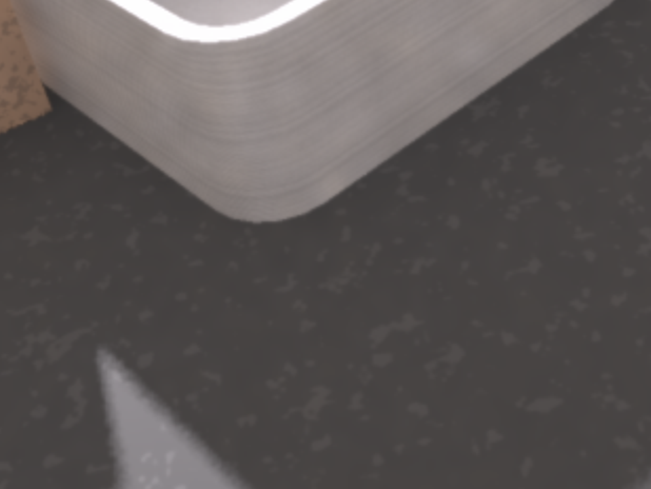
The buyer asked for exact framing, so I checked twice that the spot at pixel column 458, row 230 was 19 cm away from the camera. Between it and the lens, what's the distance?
19 cm
